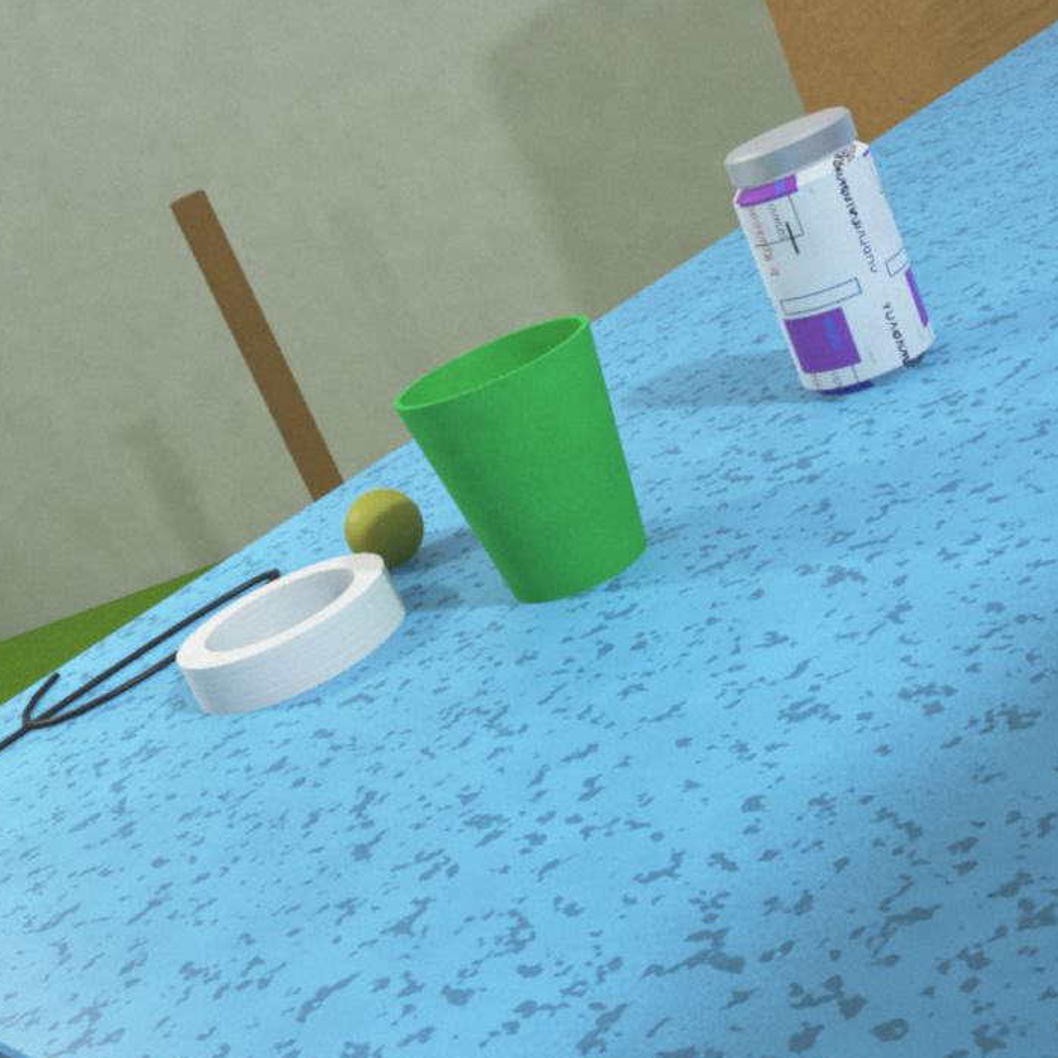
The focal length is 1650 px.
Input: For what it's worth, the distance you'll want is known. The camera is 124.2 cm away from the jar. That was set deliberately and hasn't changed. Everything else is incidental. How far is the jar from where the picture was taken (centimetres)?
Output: 124.2
